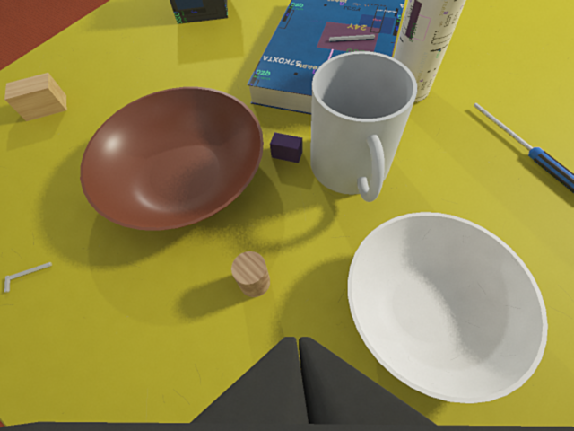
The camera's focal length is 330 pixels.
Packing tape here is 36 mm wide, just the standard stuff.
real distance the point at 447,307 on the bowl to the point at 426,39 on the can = 265 mm.
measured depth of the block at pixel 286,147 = 358 mm.
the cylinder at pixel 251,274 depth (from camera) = 273 mm.
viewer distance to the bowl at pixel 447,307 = 286 mm.
